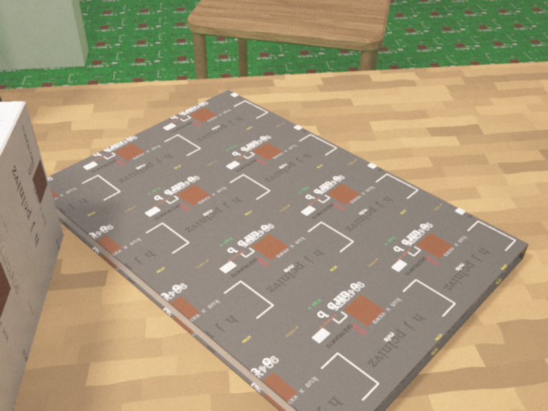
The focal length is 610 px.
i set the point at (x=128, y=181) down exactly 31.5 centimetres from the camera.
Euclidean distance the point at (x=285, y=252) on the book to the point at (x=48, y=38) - 194.4 centimetres
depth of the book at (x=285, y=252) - 27.7 centimetres
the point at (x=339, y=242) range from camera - 28.2 centimetres
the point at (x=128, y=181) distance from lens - 31.5 centimetres
